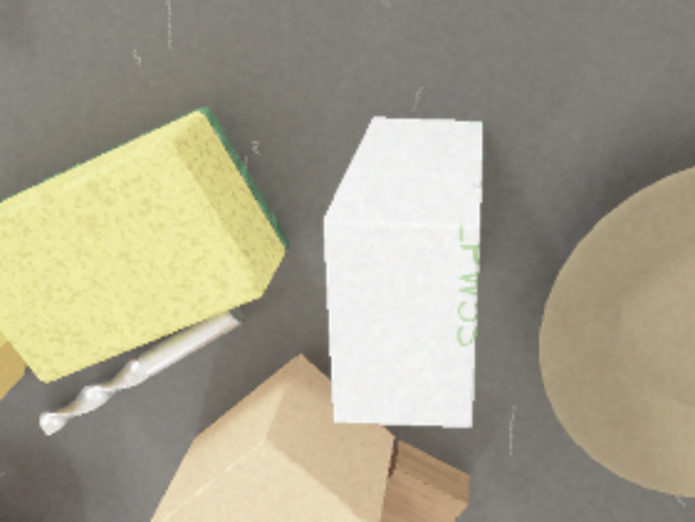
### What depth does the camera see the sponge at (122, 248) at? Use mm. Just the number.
267

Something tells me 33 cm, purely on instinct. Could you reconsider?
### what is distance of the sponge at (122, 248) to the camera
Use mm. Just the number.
267

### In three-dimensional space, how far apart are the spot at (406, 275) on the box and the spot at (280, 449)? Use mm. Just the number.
109

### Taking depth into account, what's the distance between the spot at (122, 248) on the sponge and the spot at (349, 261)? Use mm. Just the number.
101

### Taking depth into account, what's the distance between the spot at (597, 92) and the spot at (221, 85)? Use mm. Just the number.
130

